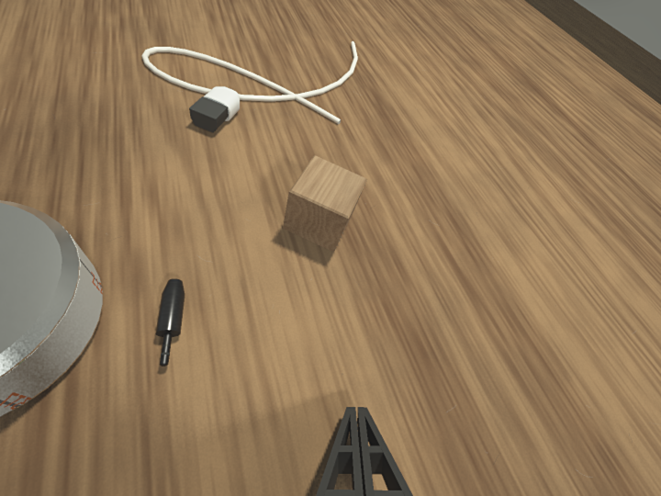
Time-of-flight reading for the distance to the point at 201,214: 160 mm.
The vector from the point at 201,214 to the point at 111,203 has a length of 41 mm.
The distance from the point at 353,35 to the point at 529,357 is 313 mm.
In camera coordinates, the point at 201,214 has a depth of 160 mm.
